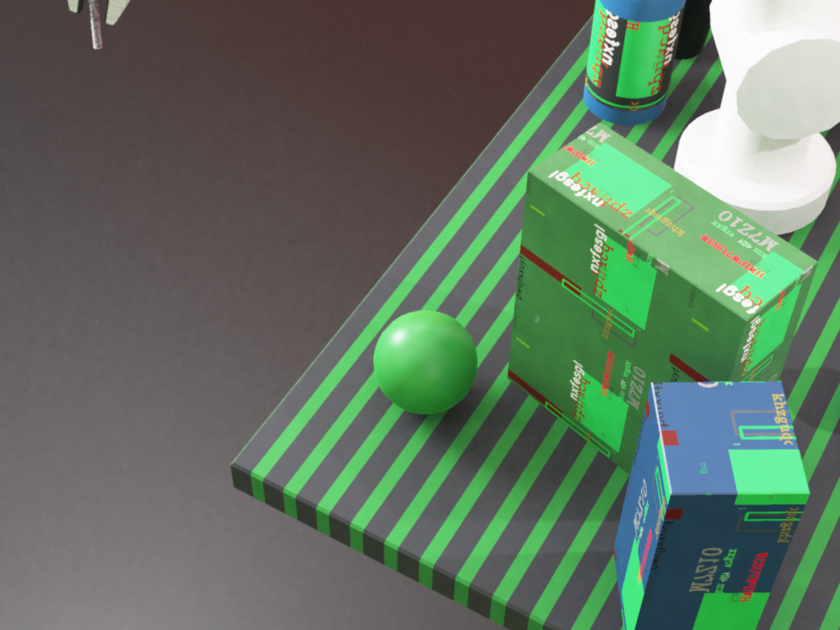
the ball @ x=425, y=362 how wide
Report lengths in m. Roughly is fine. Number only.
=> 0.07
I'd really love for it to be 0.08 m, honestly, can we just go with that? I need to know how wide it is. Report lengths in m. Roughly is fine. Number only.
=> 0.07
